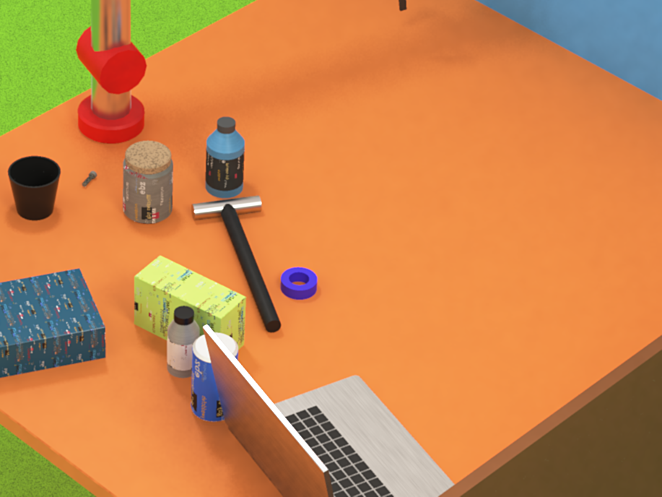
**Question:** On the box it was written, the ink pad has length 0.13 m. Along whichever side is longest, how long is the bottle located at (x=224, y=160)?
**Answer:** about 0.14 m

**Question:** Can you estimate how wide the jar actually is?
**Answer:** about 0.08 m

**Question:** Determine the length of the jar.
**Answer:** about 0.13 m

